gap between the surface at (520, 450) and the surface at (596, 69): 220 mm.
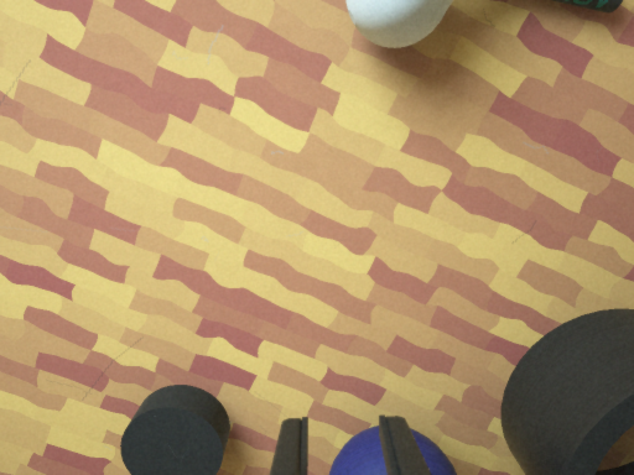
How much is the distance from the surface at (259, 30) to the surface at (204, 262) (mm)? 131
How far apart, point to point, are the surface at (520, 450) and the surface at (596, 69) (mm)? 220
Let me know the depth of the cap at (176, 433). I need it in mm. 244
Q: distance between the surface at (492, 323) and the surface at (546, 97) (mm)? 134
